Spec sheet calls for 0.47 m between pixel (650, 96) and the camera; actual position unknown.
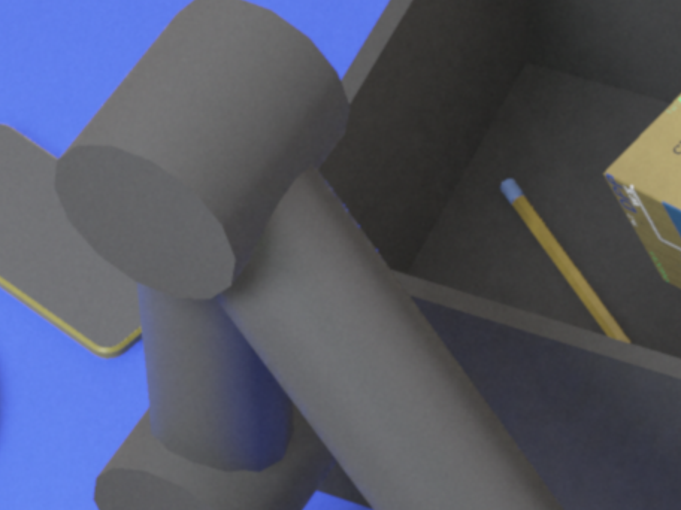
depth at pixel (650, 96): 1.73 m
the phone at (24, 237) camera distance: 1.69 m
